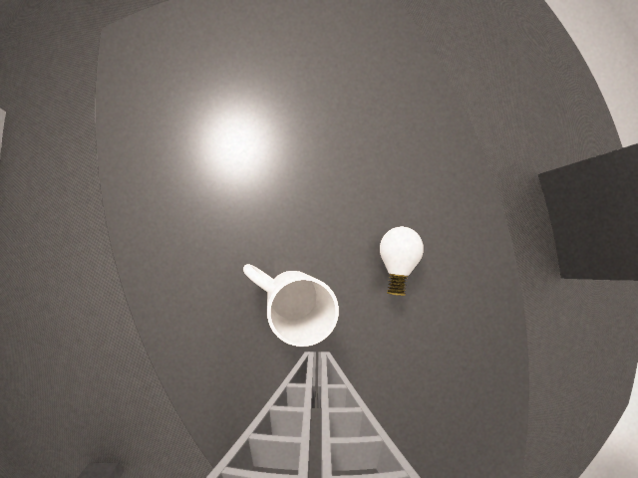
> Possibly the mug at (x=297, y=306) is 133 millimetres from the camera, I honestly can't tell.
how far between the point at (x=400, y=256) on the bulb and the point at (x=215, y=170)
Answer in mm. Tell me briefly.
Around 259 millimetres, point to point.
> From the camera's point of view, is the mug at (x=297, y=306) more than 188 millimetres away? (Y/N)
Y
